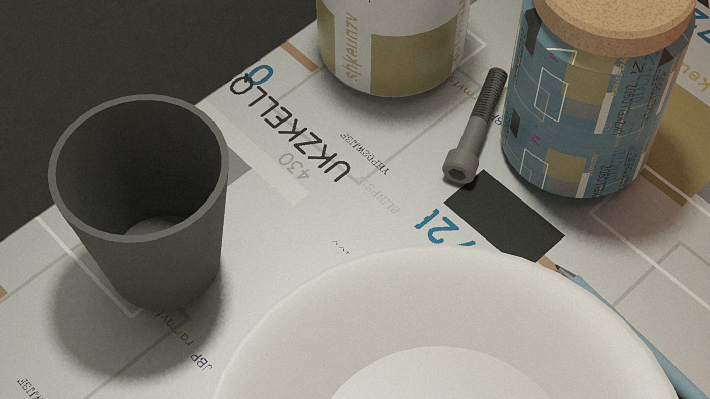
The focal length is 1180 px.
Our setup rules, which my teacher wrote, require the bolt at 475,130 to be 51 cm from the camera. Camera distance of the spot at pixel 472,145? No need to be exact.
roughly 55 cm

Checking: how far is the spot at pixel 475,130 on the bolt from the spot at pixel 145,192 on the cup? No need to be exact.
roughly 16 cm

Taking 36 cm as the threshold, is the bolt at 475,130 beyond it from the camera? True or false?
true

